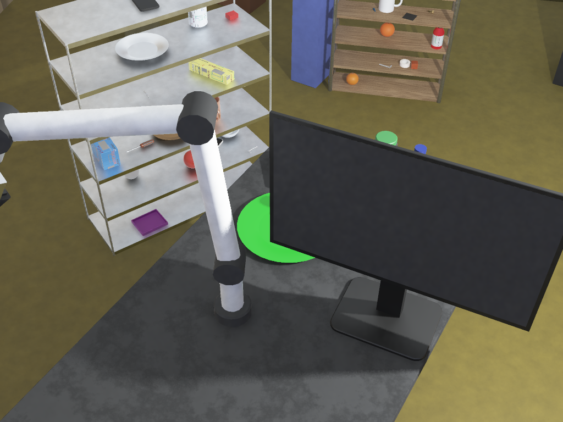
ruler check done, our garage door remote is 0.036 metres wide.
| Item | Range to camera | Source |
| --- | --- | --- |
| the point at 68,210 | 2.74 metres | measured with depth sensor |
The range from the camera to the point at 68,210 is 2.74 metres.
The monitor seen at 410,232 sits 1.25 metres from the camera.
